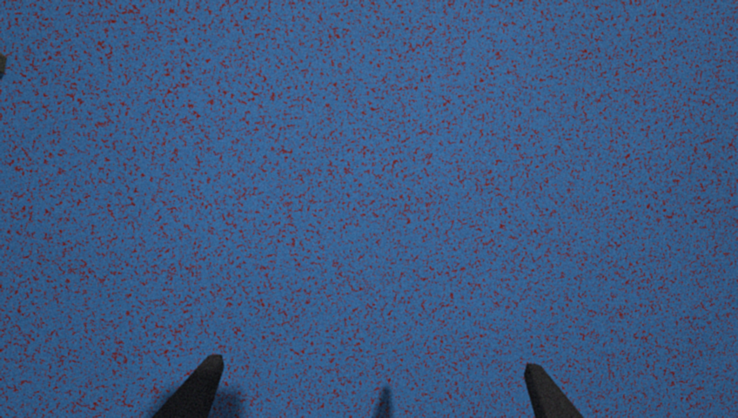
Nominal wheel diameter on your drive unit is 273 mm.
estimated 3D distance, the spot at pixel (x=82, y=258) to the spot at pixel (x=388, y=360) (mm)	130
